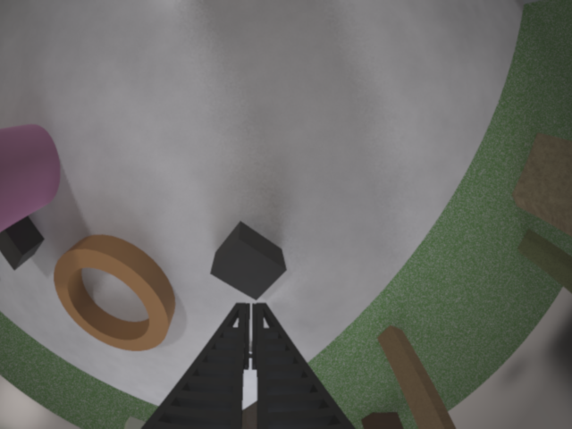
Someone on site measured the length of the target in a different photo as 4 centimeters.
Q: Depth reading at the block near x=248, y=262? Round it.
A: 14 centimeters
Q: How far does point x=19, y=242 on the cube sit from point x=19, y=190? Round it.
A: 7 centimeters
